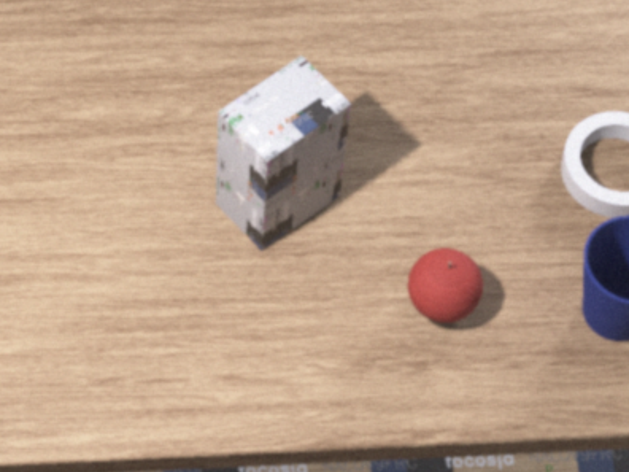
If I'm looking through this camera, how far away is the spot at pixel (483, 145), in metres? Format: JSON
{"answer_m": 2.1}
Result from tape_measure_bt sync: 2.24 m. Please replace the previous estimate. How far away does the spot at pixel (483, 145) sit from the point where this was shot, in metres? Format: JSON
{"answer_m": 2.24}
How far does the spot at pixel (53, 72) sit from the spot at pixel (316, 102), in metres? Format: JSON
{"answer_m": 0.34}
